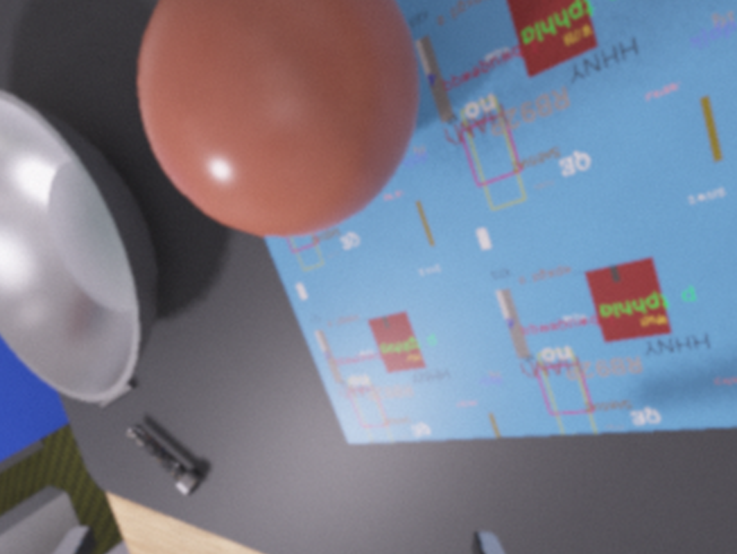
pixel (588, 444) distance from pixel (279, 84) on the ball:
12.7 cm
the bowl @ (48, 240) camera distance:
25.4 cm
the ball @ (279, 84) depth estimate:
9.4 cm
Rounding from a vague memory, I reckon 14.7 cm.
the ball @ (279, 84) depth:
9.4 cm
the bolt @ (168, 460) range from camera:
26 cm
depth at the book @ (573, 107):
12.2 cm
